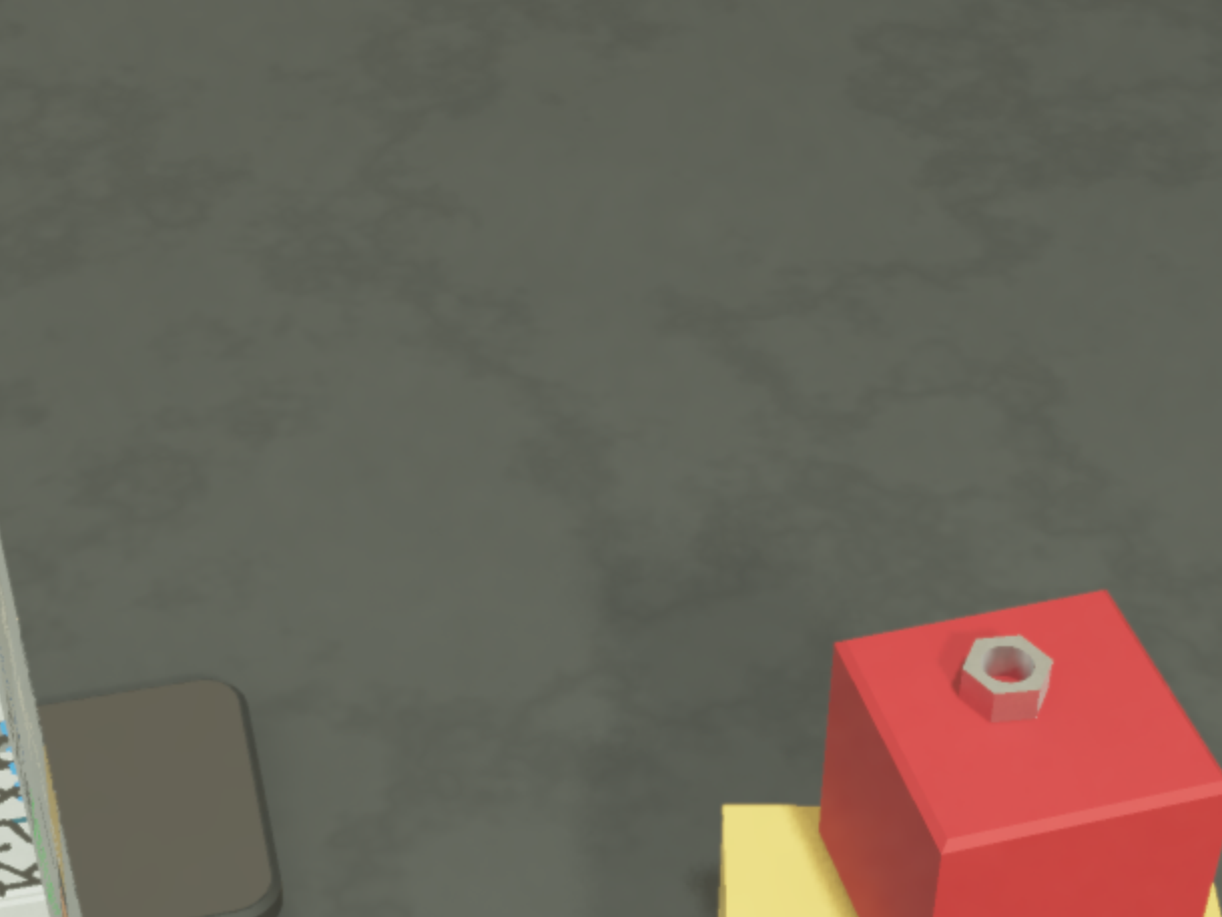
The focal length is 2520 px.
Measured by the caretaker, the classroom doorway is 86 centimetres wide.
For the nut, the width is 1.3 centimetres.
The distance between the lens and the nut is 41.2 centimetres.
